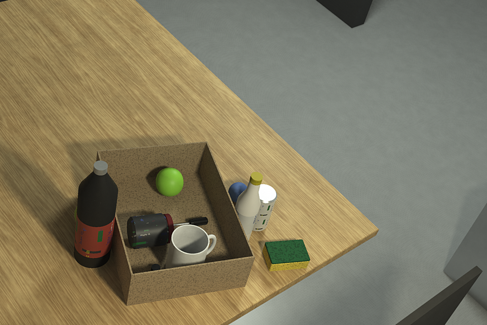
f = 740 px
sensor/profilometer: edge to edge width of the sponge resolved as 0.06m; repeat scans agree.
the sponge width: 0.06m.
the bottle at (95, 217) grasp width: 0.07m.
